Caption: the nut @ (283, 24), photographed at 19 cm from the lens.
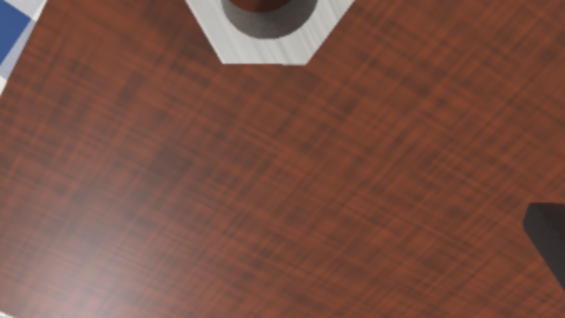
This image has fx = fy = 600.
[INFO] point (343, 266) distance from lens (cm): 27.2
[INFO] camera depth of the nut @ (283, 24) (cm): 19
